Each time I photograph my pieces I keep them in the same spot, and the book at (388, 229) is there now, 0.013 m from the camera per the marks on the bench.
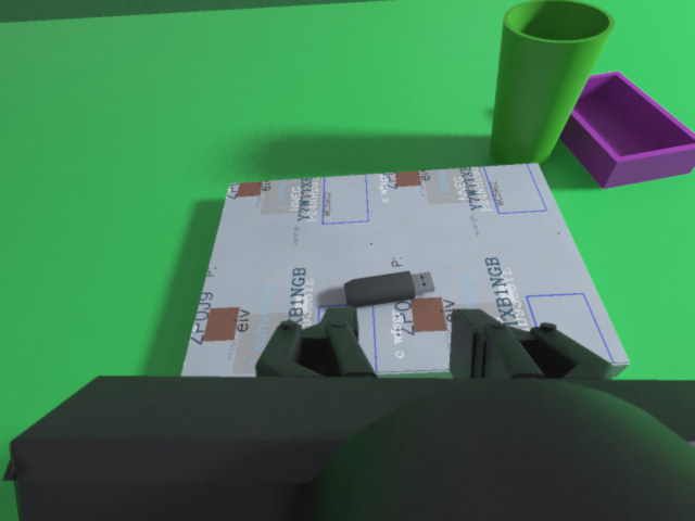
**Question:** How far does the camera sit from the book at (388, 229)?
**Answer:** About 0.285 m, going by the photo. Is 0.013 m a typo?

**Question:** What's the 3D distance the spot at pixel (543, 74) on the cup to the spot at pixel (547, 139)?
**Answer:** Approximately 0.058 m.

